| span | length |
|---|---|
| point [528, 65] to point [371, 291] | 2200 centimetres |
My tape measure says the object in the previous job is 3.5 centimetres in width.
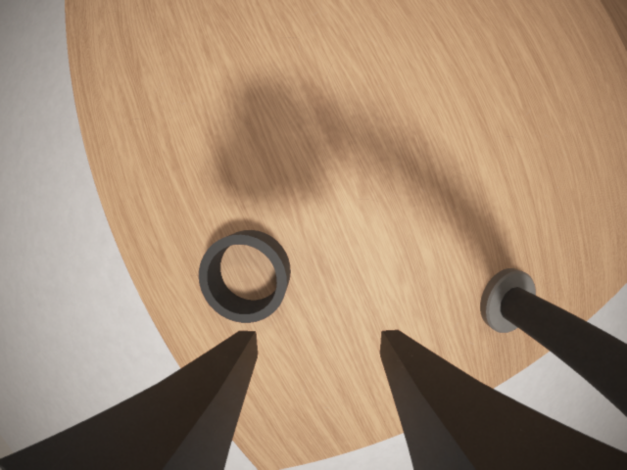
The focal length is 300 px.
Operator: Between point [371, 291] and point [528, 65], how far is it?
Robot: About 40.8 centimetres, going by the photo. Is 2200 centimetres a typo?
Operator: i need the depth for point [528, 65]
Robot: About 30.7 centimetres.
